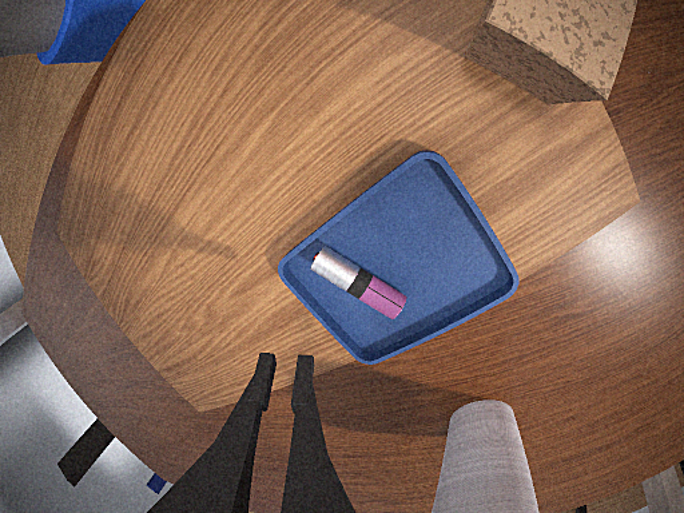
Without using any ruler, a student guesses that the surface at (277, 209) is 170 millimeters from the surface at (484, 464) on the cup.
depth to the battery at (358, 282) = 146 millimeters
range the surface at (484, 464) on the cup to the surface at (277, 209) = 190 millimeters
